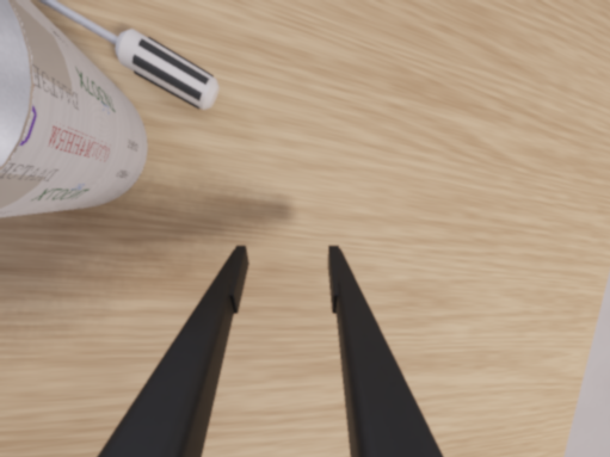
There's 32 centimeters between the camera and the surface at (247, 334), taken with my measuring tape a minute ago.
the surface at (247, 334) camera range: 32 centimeters
